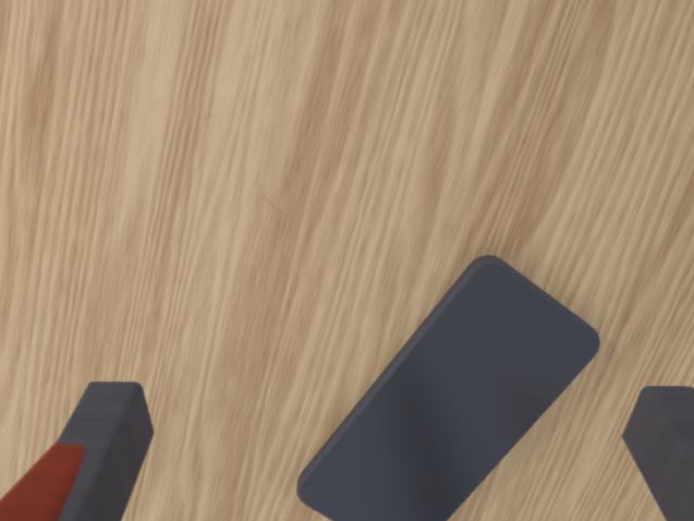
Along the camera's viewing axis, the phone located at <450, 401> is 23.8 centimetres out.
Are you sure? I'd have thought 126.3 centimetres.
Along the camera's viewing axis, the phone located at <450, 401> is 23.8 centimetres out.
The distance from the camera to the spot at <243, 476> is 25.5 centimetres.
